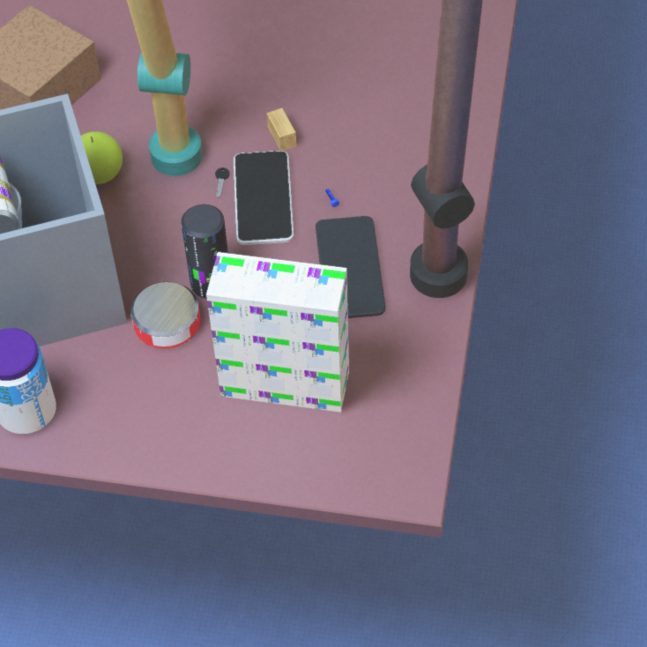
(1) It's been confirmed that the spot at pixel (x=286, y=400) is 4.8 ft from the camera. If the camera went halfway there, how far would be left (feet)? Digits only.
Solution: 2.4
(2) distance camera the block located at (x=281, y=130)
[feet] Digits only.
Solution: 5.3
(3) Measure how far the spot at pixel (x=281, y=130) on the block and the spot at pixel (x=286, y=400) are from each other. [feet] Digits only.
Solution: 1
